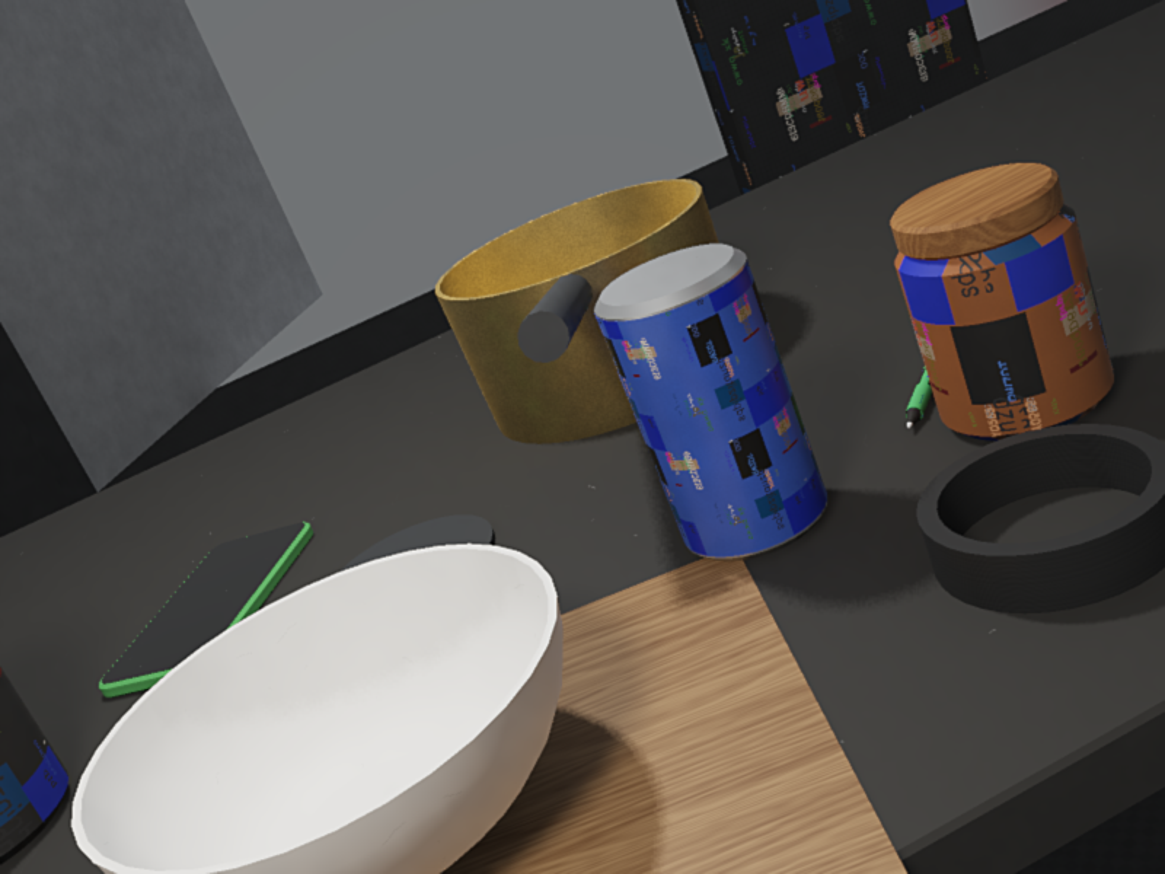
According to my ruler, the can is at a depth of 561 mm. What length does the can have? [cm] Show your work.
Depth ≈ 56.1 cm (from the question)
Endpoints: (660, 256), (762, 554)
Apparent span = √((762 - 660)² + (554 - 256)²) = 315 px
Focal length ≈ 1330 px
Physical span = depth × apparent span / focal length = 56.1 × 315 / 1330 = 13.3 cm
